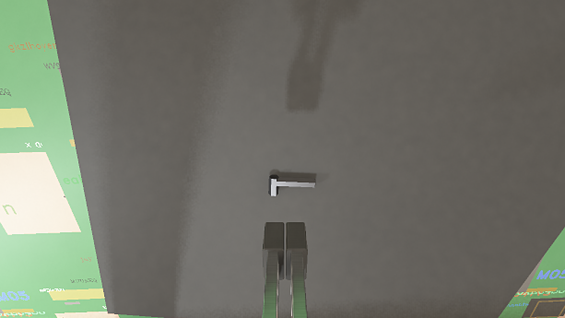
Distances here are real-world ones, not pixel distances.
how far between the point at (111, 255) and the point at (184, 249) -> 70 millimetres
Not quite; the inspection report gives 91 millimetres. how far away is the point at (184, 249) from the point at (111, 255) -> 91 millimetres
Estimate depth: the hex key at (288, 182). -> 284 millimetres
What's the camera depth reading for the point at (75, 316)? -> 383 millimetres
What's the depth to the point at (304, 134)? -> 272 millimetres
